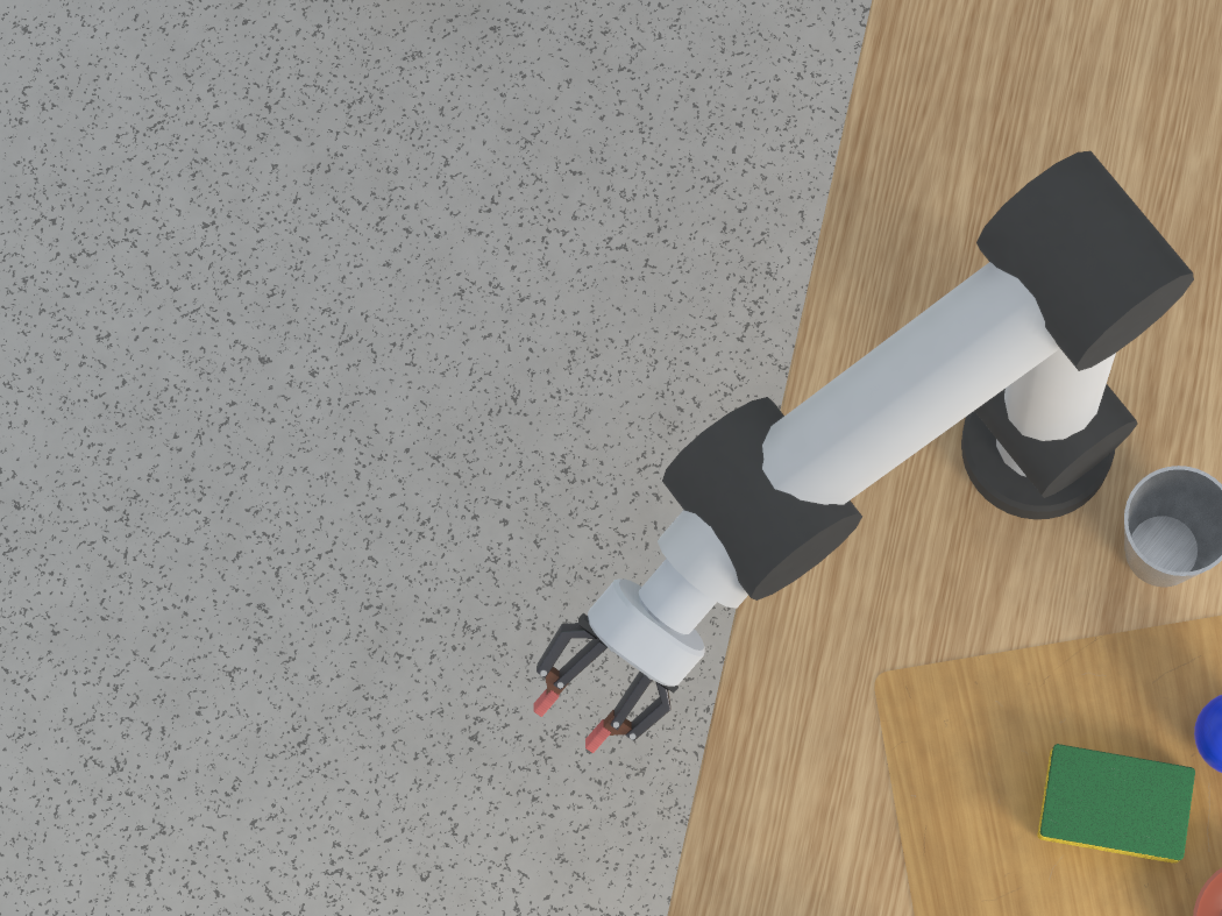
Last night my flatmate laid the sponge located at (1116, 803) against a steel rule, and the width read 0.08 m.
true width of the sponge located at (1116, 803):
0.08 m.
